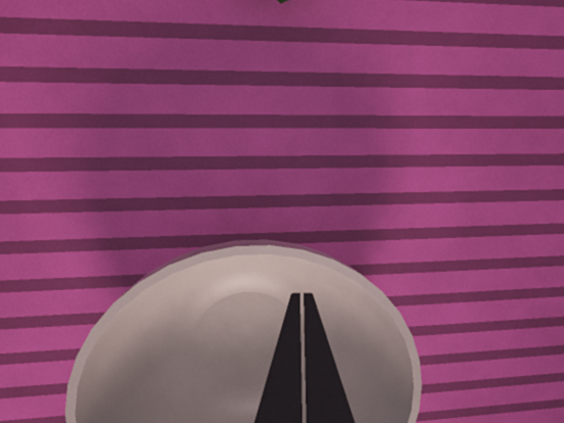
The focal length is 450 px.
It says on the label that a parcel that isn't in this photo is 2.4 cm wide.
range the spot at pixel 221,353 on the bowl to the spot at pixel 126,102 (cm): 11
